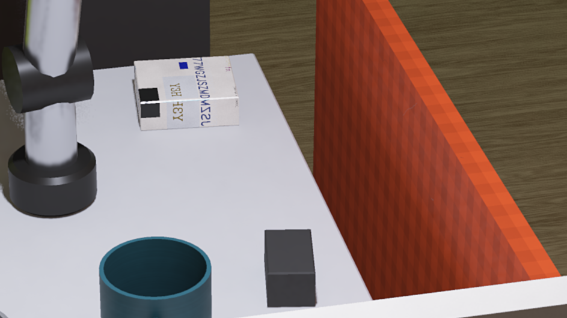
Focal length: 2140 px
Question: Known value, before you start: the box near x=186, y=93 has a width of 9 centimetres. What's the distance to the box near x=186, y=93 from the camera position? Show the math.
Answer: Real span ≈ 9.0 cm (as stated)
Endpoints: (135, 96), (236, 90)
Span in pixels = √((236 - 135)² + (96 - 90)²) = 101 px
Distance = focal length × real span / span in pixels = 2140 × 9.0 / 101 = 190.7 cm
